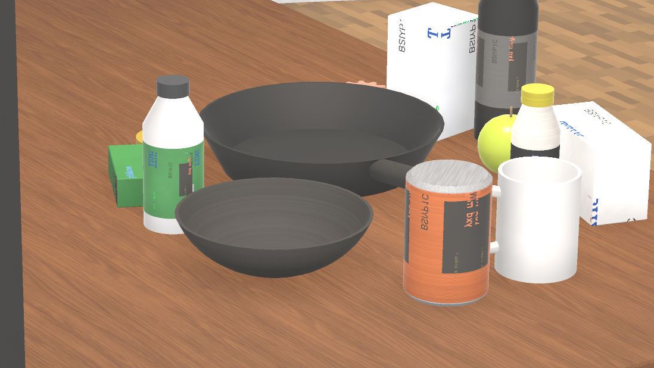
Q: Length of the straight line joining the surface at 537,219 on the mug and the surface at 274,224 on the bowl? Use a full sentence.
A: Measured point to point, the surface at 537,219 on the mug and the surface at 274,224 on the bowl are 0.8 feet apart.
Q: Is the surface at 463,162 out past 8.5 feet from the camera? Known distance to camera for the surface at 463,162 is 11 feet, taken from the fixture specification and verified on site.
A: yep
